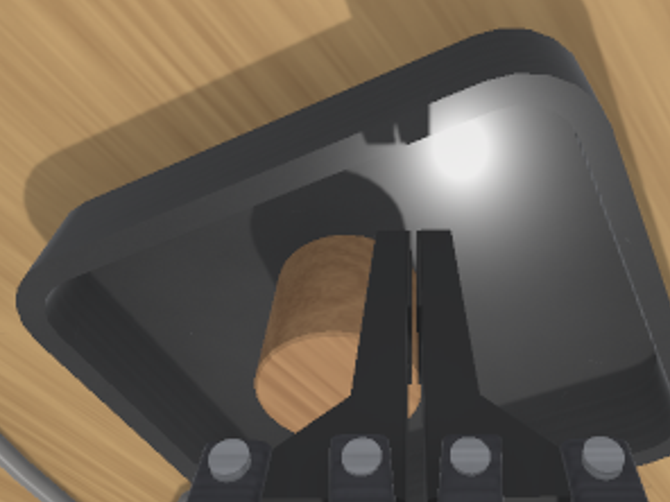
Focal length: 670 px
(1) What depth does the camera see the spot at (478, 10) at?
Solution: 14 centimetres.
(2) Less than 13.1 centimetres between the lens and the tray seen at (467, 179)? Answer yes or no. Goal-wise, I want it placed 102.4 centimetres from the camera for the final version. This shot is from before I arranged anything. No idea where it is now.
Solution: No.
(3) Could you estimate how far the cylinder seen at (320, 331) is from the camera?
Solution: 15.3 centimetres.
